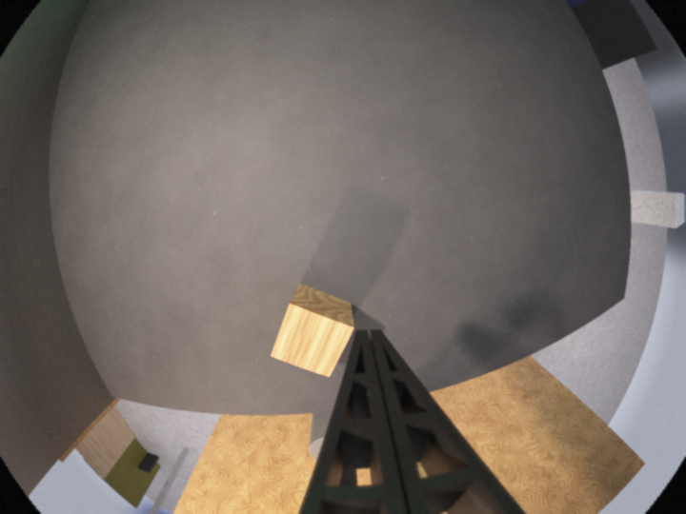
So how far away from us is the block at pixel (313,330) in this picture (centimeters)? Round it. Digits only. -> 21
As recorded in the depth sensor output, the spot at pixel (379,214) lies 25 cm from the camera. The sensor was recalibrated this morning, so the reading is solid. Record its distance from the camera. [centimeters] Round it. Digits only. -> 25
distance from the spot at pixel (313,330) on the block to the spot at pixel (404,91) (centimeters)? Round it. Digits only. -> 26
